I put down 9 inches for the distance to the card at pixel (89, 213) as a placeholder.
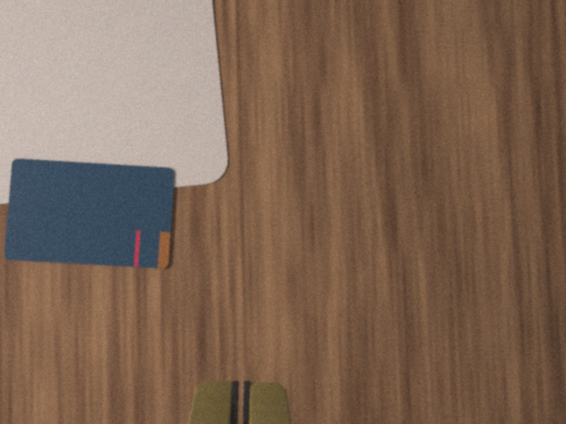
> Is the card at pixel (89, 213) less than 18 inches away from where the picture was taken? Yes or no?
yes
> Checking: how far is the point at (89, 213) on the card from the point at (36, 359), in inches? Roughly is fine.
3 inches
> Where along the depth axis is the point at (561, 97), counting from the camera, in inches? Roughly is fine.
12 inches
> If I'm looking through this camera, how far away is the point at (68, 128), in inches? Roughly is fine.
11 inches
